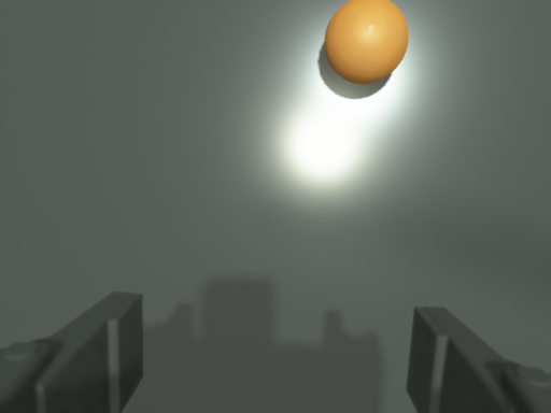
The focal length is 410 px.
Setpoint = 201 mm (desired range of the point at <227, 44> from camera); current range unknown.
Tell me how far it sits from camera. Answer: 223 mm.
